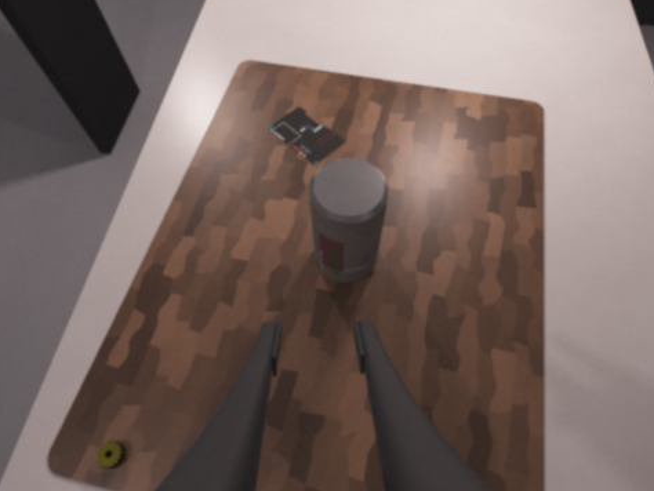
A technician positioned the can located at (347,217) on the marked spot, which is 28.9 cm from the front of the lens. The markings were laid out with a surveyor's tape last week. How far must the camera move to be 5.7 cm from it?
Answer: 23.2 cm
